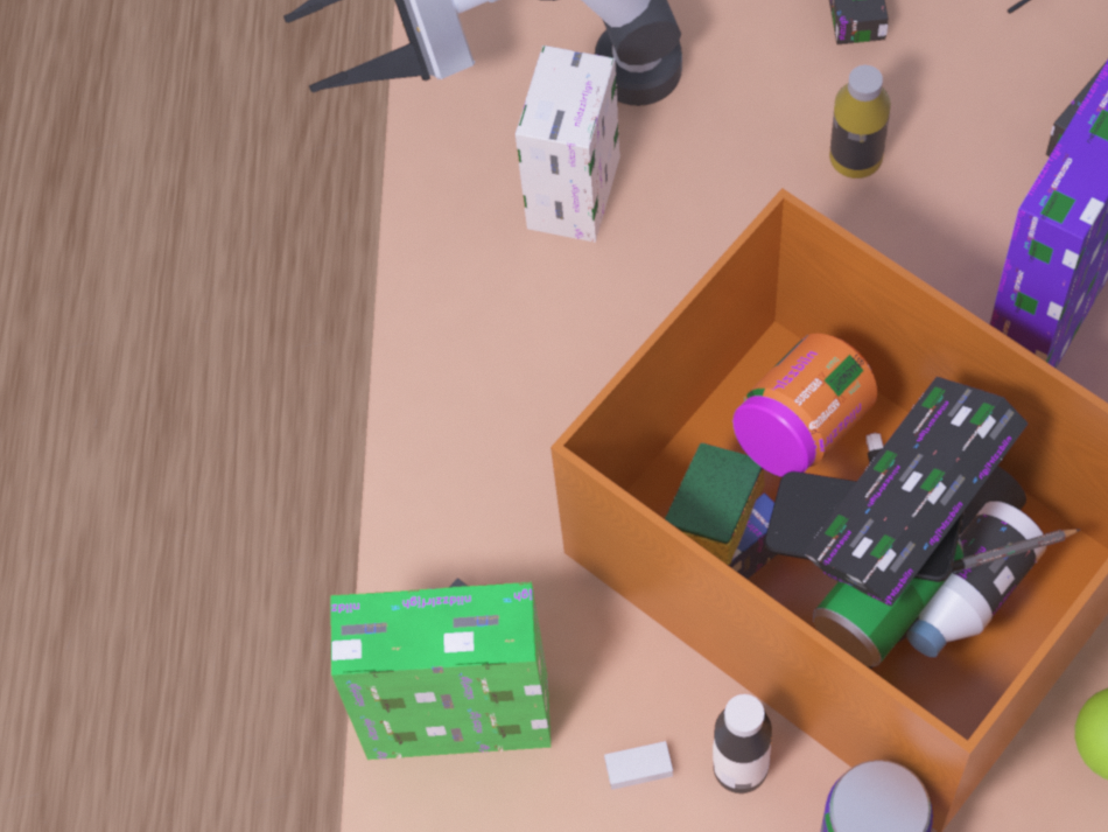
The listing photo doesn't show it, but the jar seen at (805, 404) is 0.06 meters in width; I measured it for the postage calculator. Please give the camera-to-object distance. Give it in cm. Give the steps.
True size ≈ 6.0 cm (from the question)
Opposite edges: (770, 370), (839, 439)
Size in the image = √((839 − 770)² + (439 − 370)²) = 98 px
Focal length ≈ 2300 px
Depth = focal length × true size ÷ size in the image = 2300 × 6.0 ÷ 98 = 140.8 cm
